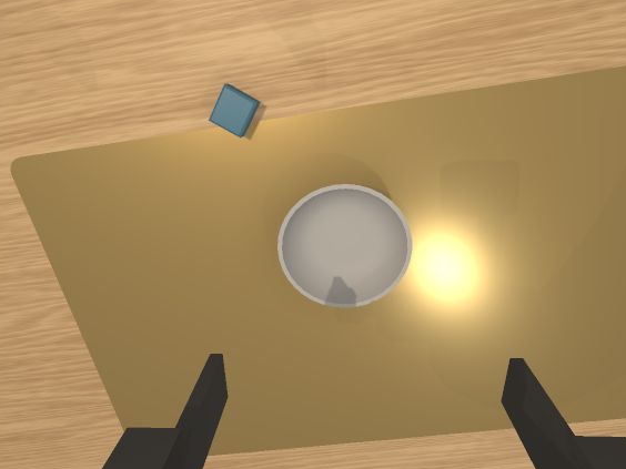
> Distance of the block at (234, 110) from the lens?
I'd say 229 mm.
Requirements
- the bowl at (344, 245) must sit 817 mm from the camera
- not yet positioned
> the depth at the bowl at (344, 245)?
Roughly 268 mm.
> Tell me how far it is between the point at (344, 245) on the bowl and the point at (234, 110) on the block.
Around 117 mm, point to point.
